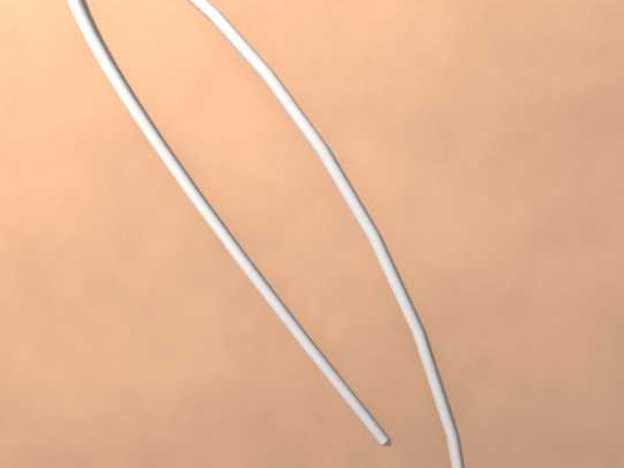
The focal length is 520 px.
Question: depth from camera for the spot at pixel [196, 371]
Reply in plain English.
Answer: That's 235 mm.

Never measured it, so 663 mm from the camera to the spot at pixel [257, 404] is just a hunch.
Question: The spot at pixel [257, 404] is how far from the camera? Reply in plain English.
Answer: It's roughly 241 mm from the lens.

